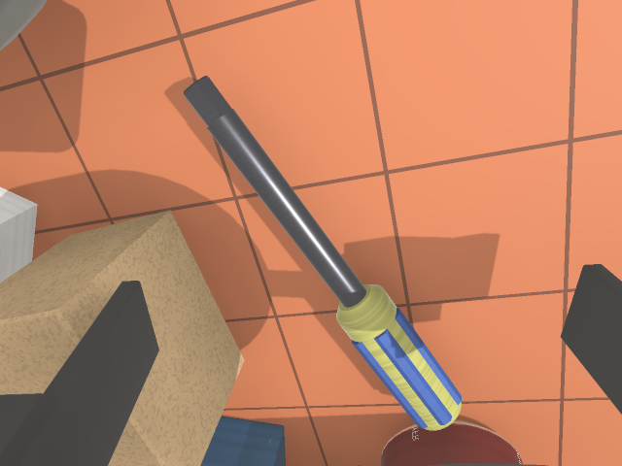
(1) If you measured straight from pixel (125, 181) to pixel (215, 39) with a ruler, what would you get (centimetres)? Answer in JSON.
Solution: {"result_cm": 5.3}
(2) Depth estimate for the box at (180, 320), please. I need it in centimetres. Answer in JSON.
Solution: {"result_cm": 12.4}
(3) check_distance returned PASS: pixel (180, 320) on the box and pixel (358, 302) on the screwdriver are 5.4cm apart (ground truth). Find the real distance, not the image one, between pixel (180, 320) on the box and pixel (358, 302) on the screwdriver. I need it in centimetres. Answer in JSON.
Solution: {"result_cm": 5.4}
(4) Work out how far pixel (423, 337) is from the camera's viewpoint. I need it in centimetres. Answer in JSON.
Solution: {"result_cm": 13.8}
